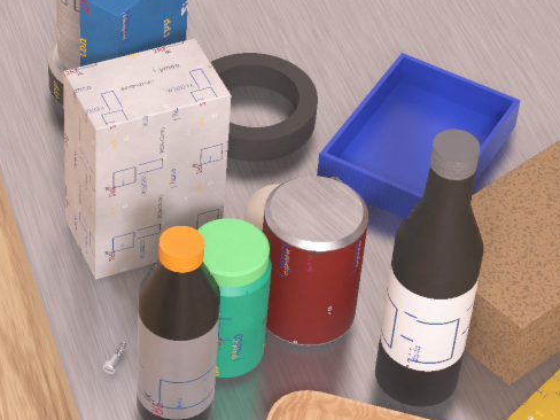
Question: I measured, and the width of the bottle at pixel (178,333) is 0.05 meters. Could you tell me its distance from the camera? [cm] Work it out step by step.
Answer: Physical span = 5.0 cm (from the question)
Edge pixels: (137, 326), (216, 329)
Span in the image = sqrt((216 - 137)**2 + (329 - 326)**2) = 79 px
Focal length ~ 1980 px
Distance from the camera = focal length * physical span / span in the image = 1980 * 5.0 / 79 = 125.3 cm
